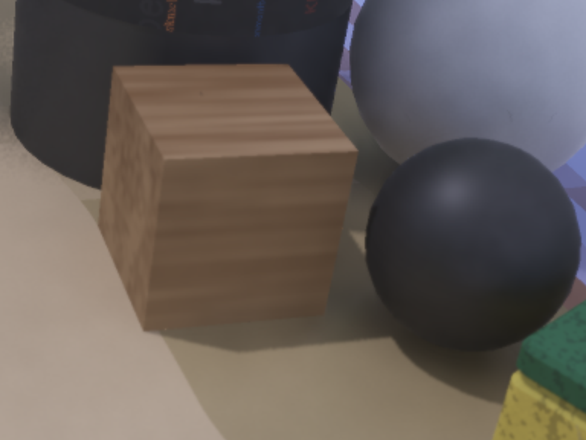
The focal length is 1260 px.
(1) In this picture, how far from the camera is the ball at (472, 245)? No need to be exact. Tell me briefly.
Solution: 22 cm or so.
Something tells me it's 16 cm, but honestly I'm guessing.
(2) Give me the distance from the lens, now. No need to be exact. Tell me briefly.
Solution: Approximately 22 cm.
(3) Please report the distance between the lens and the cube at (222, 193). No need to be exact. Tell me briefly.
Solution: 22 cm from the camera.
